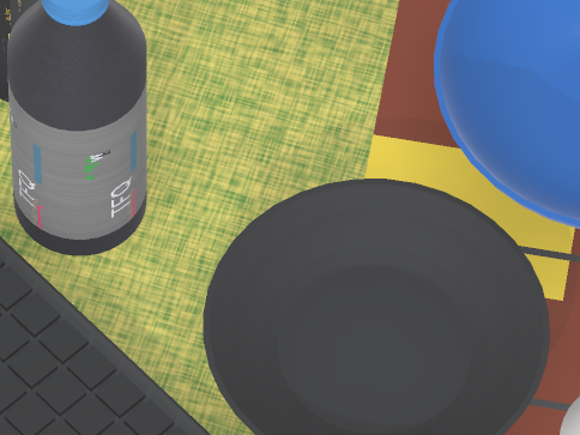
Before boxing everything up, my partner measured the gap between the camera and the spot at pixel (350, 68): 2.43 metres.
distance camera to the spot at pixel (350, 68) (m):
2.43
